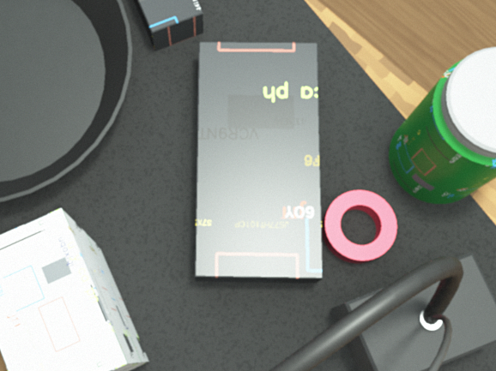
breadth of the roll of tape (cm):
5
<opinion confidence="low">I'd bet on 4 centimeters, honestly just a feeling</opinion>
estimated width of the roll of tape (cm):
5
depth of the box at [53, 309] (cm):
42
